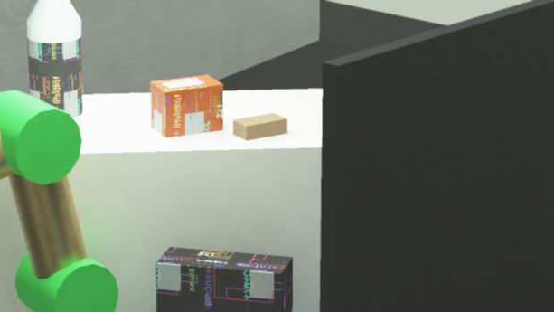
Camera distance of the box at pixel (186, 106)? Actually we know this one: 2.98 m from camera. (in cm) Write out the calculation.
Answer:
Depth = 298.0 cm (as stated)
So the depth is 298.0 cm.
